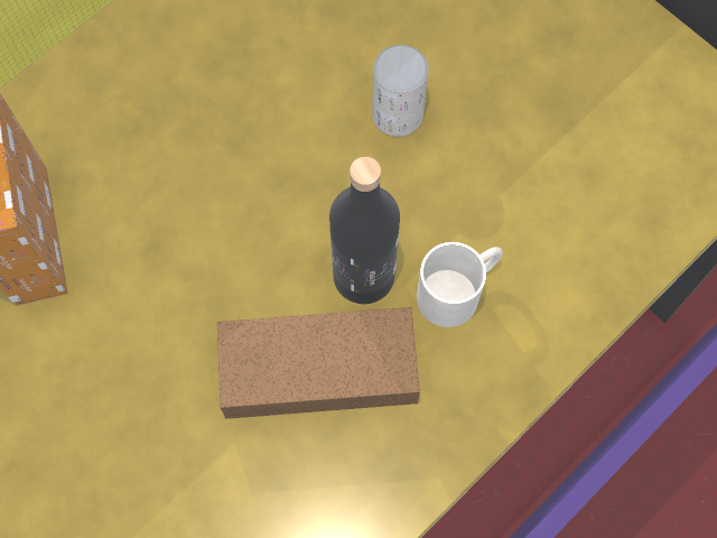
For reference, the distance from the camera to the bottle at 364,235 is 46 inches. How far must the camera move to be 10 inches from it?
36 inches.
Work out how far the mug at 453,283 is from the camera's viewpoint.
53.7 inches.
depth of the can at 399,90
52.1 inches.
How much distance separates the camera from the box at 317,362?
50.1 inches.
